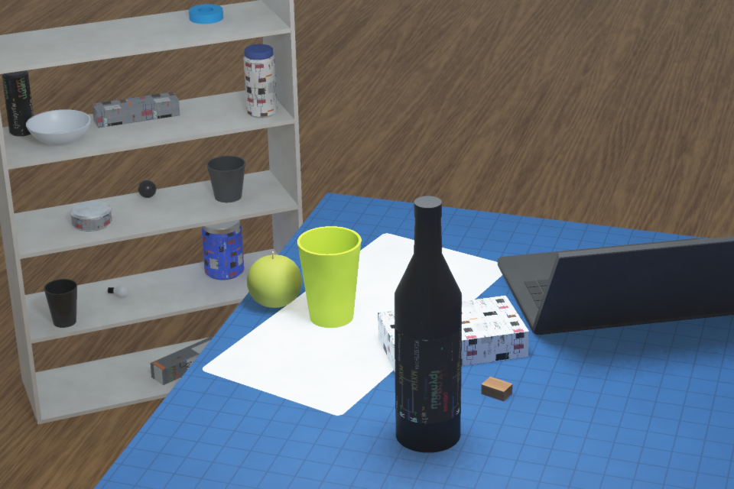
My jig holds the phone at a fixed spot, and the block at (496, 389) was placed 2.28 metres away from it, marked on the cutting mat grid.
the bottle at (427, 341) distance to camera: 2.09 metres
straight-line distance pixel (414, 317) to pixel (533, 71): 4.33 metres
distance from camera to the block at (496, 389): 2.28 metres
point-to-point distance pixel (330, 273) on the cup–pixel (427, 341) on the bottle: 0.37 metres
